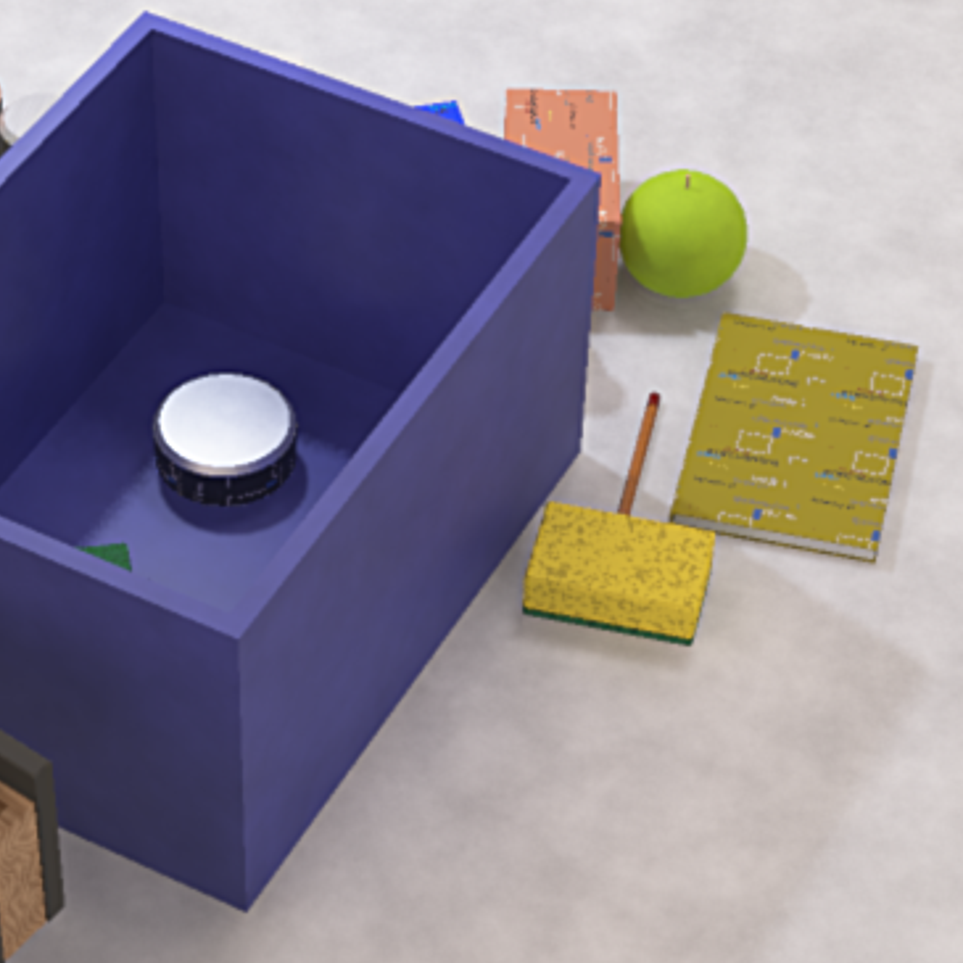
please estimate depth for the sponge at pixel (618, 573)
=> 1.96 metres
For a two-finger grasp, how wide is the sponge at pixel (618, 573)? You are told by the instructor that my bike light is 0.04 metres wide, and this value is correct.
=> 0.07 metres
